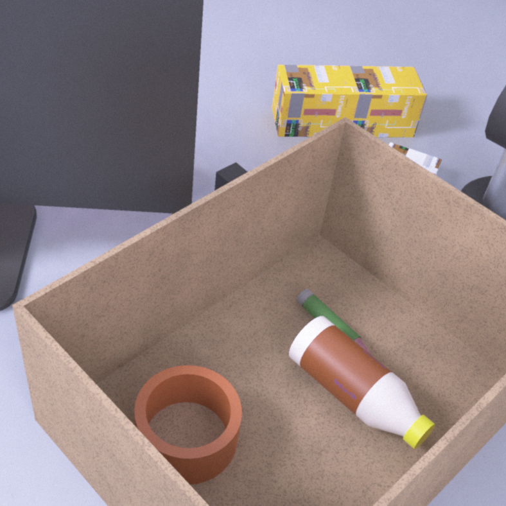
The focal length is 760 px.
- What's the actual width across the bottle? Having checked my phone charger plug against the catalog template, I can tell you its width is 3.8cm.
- Approx. 5.2cm
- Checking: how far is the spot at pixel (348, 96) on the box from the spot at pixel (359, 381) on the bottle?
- Approx. 43.8cm
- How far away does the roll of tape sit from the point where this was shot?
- Approx. 72.7cm
